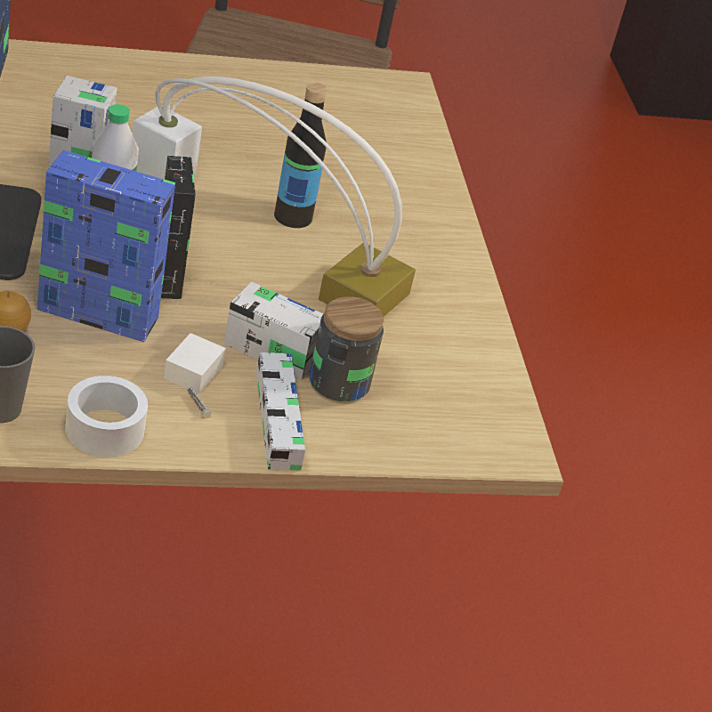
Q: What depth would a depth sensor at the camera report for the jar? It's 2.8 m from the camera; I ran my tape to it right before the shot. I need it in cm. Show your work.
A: Distance from the camera ≈ 280.0 cm (from the question)
No estimate is needed, so the answer is 280.0 cm.
